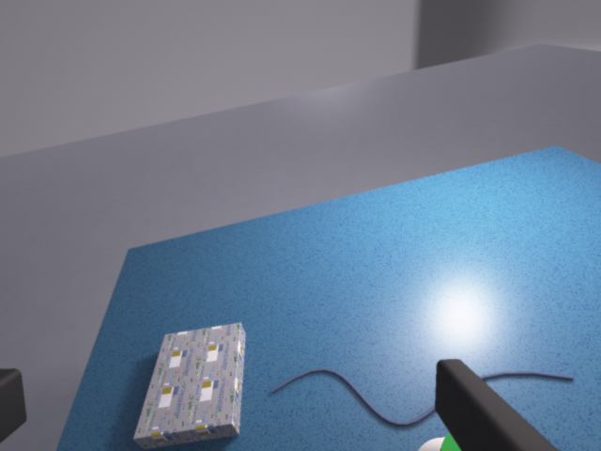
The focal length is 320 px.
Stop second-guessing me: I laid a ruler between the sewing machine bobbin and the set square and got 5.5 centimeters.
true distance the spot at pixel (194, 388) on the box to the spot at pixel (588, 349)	51 centimeters
